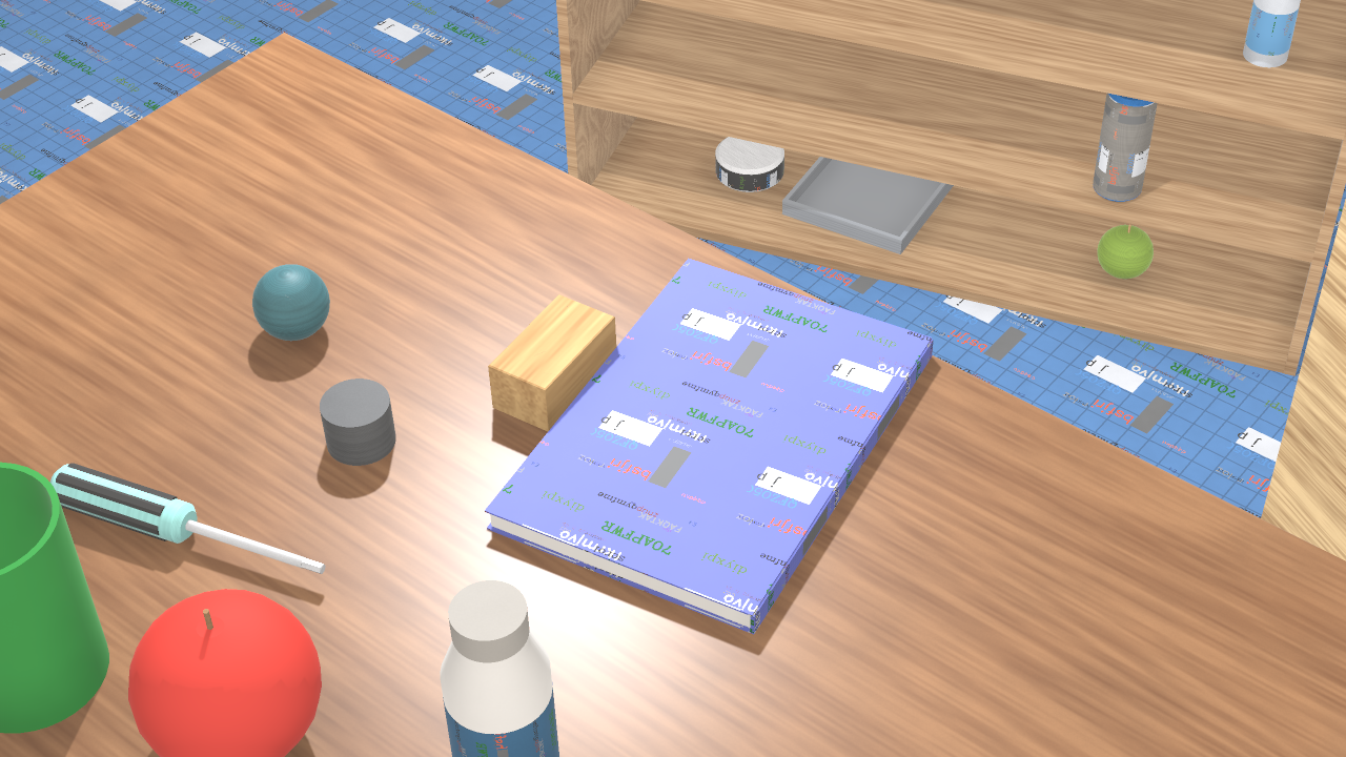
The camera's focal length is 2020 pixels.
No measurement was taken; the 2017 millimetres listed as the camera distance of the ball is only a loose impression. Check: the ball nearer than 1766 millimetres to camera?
yes

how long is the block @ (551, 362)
69 millimetres

